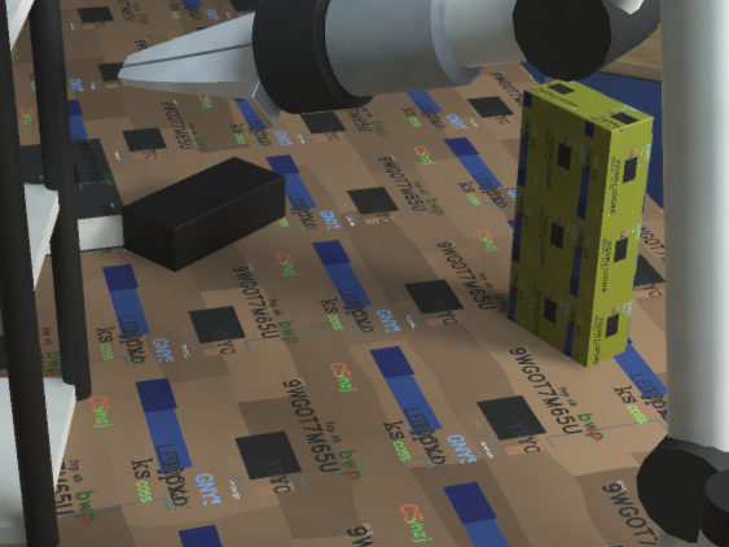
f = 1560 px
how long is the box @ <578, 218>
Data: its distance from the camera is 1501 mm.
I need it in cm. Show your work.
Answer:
Distance ≈ 150.1 cm (given)
Edge pixels: (569, 357), (590, 88)
Apparent size = √((590 − 569)² + (357 − 88)²) = 270 px
Physical size = distance × apparent size / focal length = 150.1 × 270 / 1560 = 26.0 cm
